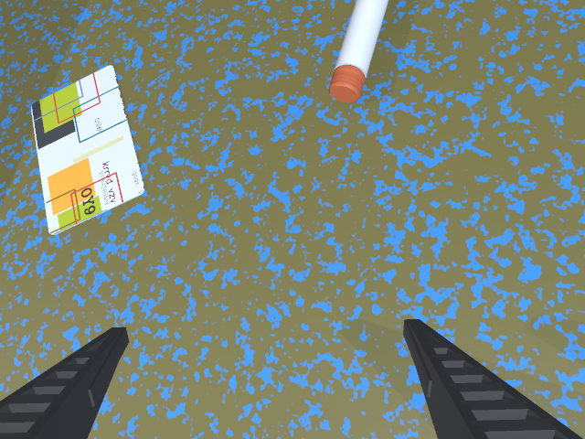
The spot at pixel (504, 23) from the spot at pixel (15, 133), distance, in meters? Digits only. 0.258
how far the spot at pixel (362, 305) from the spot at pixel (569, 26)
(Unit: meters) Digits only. 0.149
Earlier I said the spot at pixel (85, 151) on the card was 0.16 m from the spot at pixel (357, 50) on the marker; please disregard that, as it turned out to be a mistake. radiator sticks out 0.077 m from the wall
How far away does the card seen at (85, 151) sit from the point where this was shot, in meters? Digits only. 0.222
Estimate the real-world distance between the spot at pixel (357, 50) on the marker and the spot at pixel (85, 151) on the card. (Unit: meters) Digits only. 0.146
